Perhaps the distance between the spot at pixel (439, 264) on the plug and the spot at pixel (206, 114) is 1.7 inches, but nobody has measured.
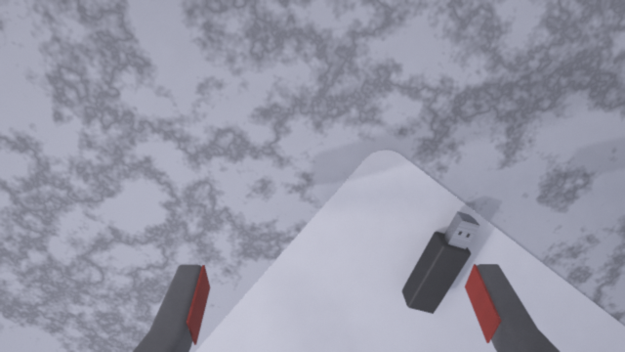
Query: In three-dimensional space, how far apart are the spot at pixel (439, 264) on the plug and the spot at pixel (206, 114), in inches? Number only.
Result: 4.2
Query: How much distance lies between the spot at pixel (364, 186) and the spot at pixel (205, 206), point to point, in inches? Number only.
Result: 2.5
